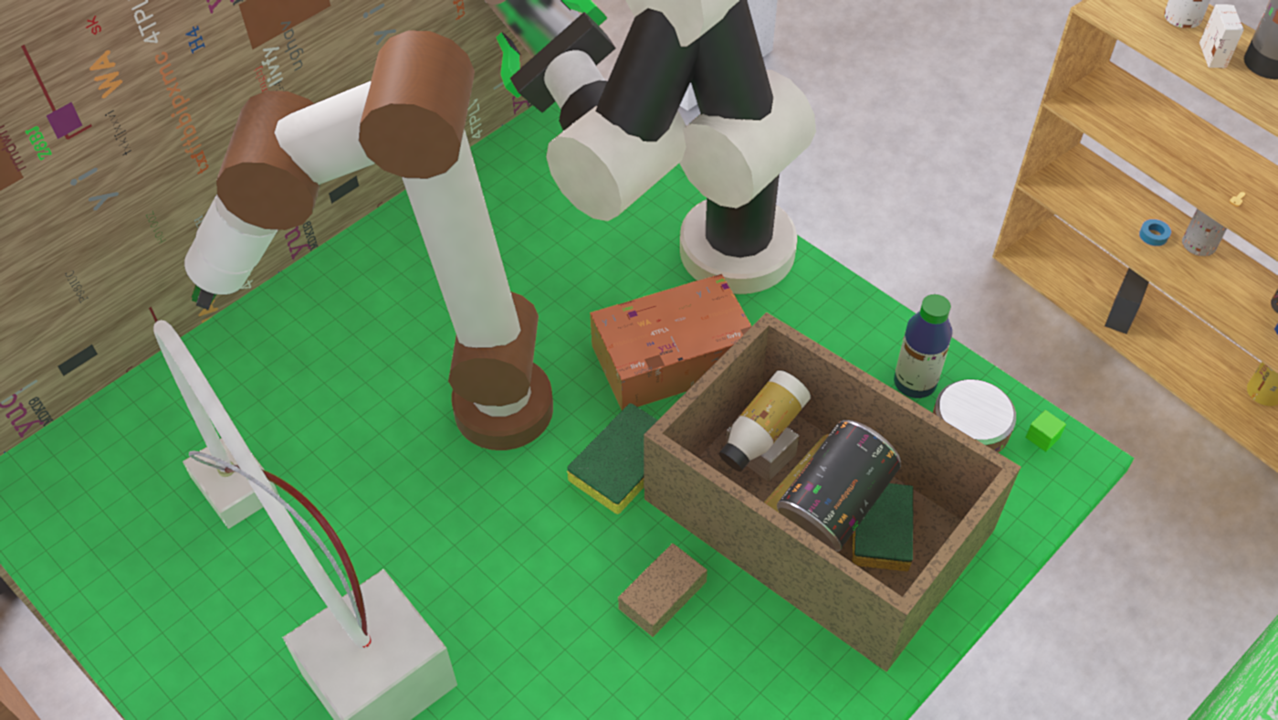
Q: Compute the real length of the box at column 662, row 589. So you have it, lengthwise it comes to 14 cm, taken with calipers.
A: 14 cm end to end.
